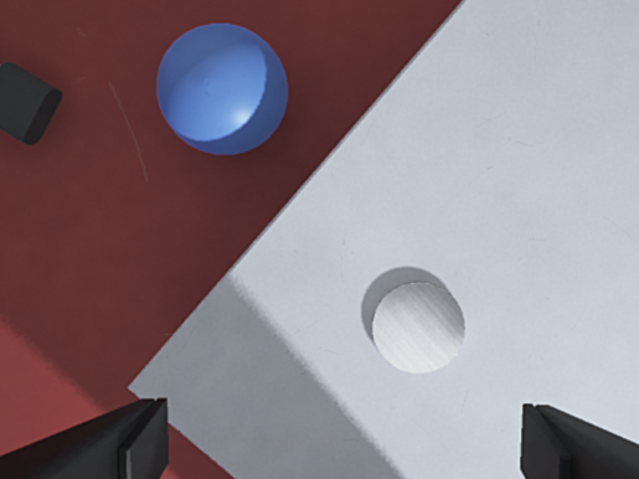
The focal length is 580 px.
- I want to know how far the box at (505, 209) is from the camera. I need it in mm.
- 157 millimetres.
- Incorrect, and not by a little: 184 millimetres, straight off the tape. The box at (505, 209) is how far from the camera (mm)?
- 184 millimetres.
